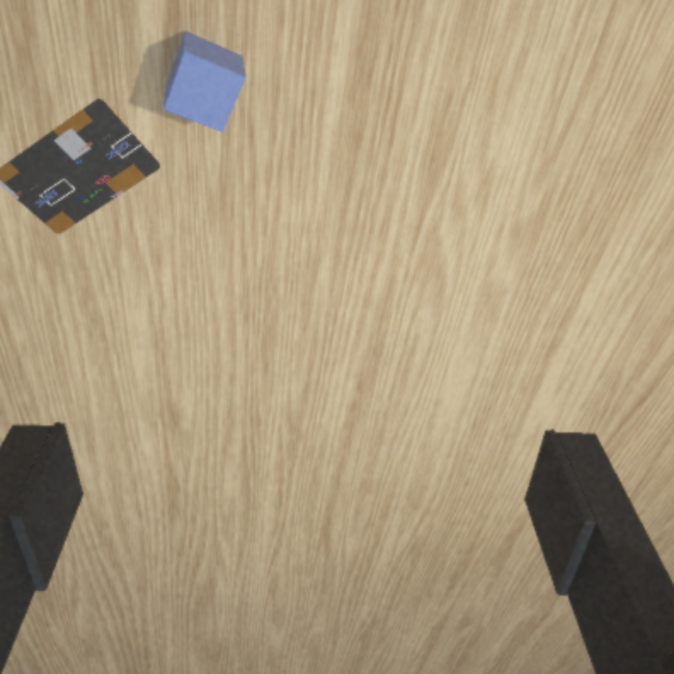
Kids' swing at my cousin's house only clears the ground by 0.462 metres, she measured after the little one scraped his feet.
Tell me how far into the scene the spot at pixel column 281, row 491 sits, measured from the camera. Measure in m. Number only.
0.646
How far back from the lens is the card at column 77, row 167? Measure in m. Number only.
0.37
